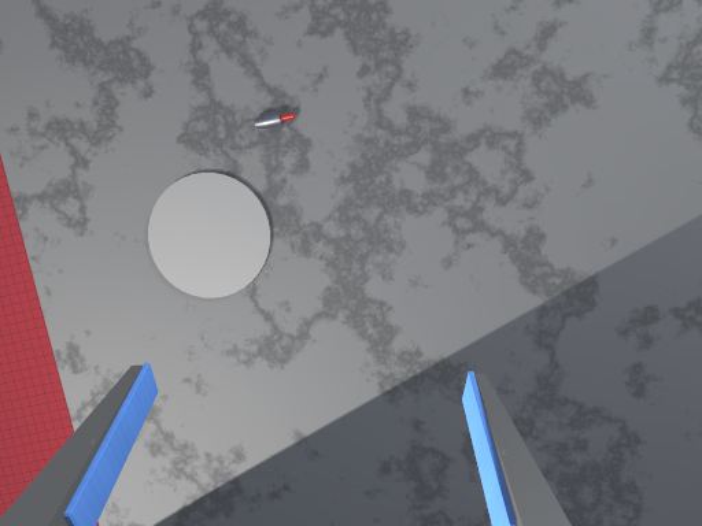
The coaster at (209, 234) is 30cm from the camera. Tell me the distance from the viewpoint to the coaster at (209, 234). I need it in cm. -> 30cm
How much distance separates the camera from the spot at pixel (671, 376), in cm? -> 28.9cm
